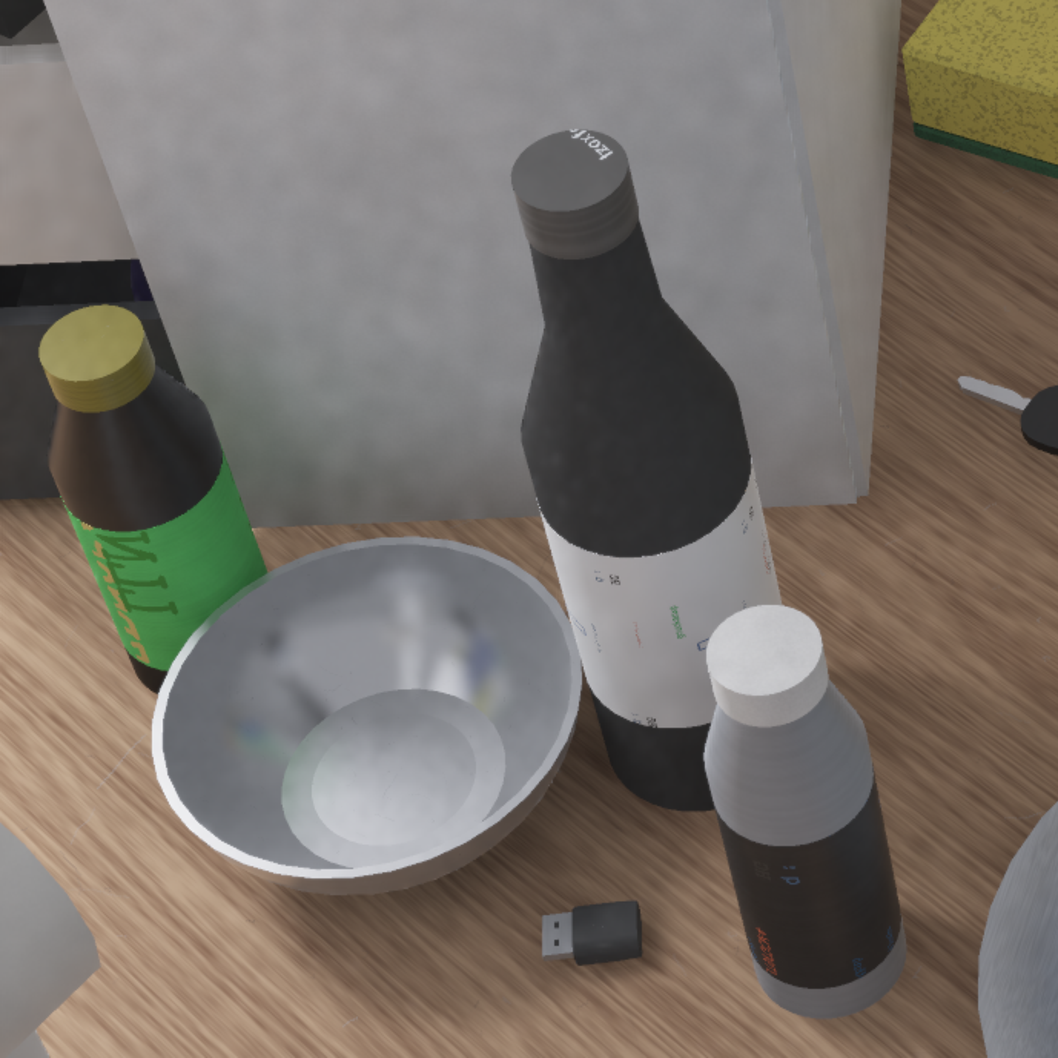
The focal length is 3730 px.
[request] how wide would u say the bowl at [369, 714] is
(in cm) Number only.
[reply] 12.3
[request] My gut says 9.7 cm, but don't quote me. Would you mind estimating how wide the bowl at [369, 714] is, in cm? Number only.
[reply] 12.3
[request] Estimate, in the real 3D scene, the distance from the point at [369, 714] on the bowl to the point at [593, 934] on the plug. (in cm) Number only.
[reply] 11.7
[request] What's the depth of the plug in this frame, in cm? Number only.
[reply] 105.8
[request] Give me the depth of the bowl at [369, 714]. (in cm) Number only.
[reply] 112.7
